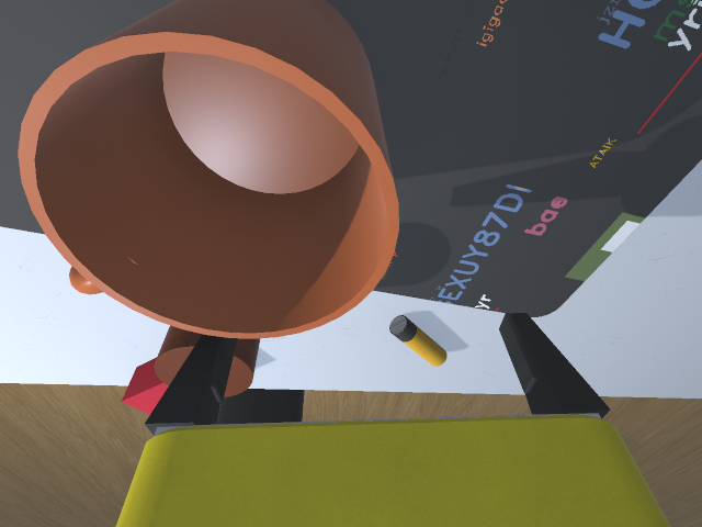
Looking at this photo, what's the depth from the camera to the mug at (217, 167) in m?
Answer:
0.172
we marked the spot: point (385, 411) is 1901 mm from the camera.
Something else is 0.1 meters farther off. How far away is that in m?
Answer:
2.001
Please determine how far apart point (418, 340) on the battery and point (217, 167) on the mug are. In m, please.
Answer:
0.16
